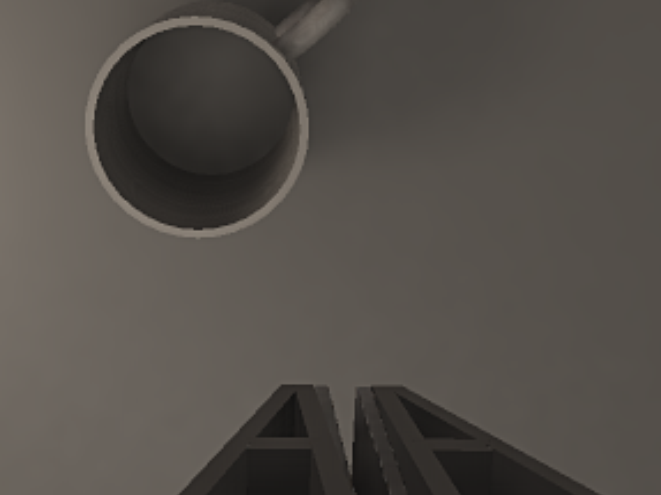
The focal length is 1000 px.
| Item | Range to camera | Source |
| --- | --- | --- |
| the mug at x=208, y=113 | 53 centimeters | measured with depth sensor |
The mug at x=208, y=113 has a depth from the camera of 53 centimeters.
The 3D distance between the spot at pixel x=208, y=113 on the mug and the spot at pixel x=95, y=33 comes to 7.4 centimeters.
